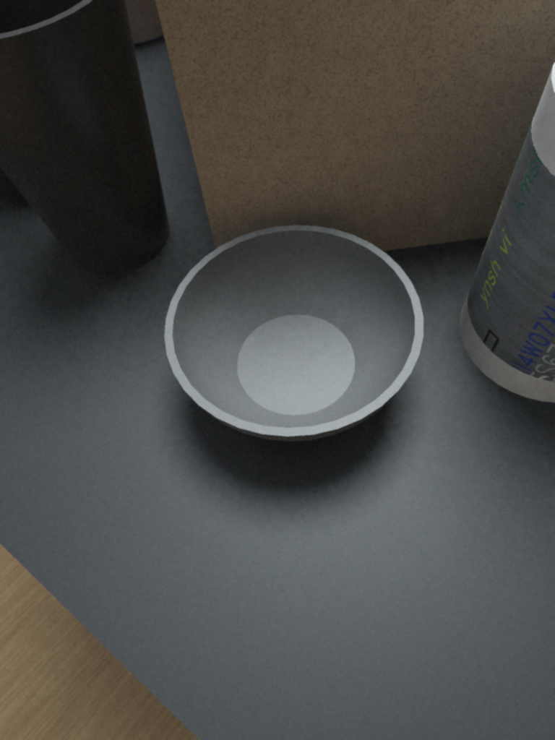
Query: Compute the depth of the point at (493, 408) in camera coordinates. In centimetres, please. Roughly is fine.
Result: It's roughly 21 centimeters from the lens.
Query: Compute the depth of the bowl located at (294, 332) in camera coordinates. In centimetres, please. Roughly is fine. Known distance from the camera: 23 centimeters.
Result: The camera is 23 centimeters from the bowl located at (294, 332).
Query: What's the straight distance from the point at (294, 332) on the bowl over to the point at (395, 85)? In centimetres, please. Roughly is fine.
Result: It comes to 10 centimeters.
